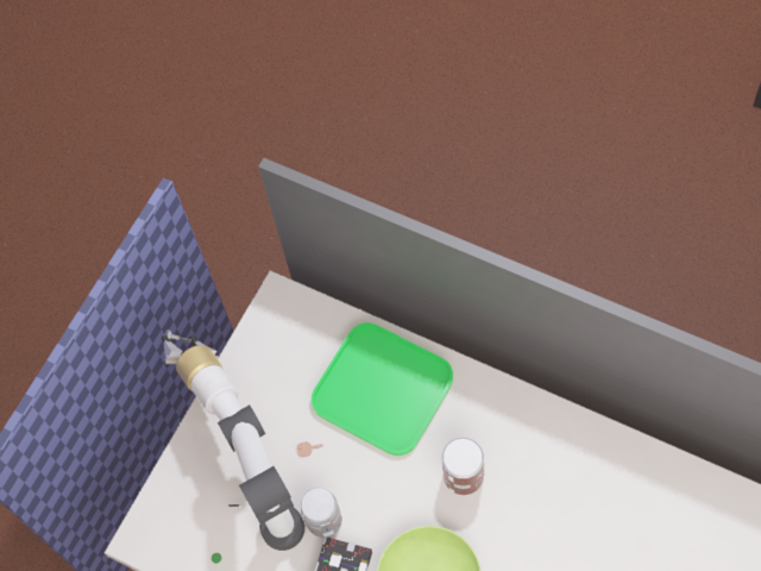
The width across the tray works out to 0.22 m.
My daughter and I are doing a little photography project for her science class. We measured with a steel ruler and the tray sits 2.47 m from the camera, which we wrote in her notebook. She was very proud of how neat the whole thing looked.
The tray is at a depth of 2.47 m.
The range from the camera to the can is 2.29 m.
